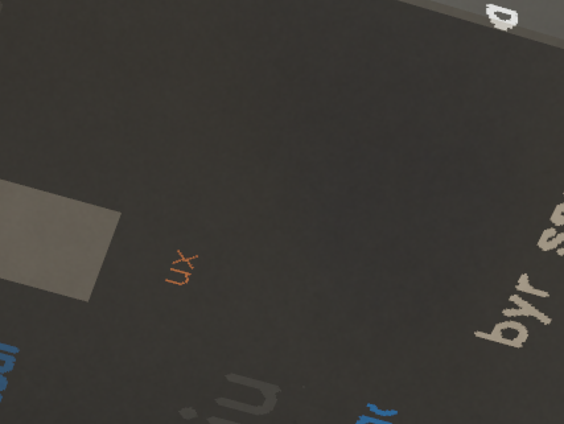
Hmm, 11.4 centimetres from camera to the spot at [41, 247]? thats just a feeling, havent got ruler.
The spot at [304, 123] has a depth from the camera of 35.3 centimetres.
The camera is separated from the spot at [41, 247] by 37 centimetres.
